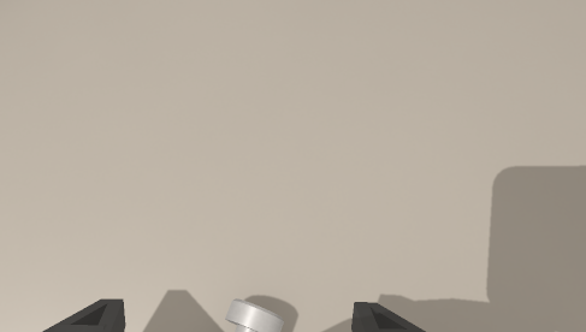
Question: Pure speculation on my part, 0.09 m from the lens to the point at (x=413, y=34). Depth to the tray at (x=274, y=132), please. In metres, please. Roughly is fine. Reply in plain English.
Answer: 0.14 m.

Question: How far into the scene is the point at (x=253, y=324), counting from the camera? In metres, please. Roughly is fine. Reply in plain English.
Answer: Around 0.11 m.

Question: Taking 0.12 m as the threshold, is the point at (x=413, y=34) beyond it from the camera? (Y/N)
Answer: Y

